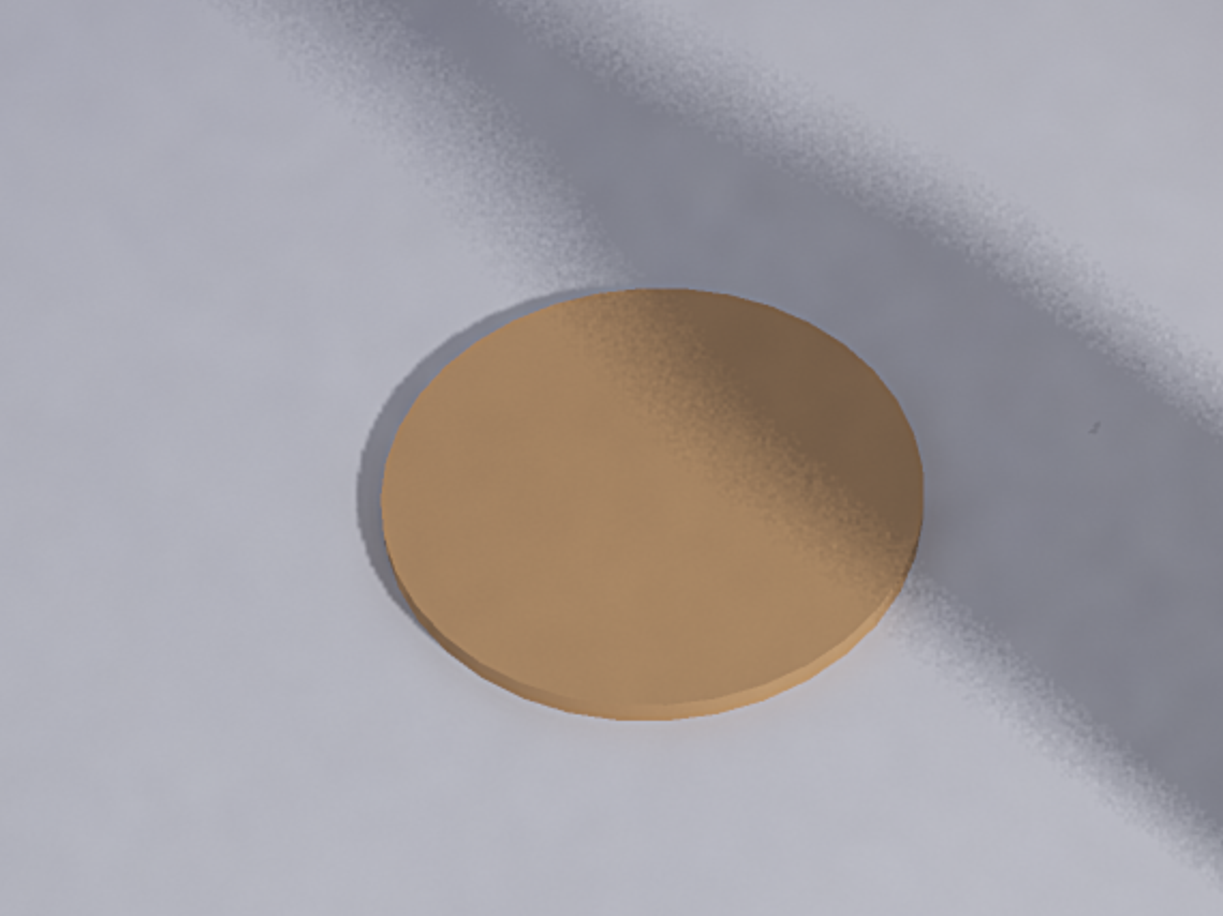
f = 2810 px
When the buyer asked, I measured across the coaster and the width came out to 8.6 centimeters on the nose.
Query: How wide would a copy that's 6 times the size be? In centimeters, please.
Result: 51.6 centimeters.
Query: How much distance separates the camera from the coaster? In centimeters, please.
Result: 44.7 centimeters.
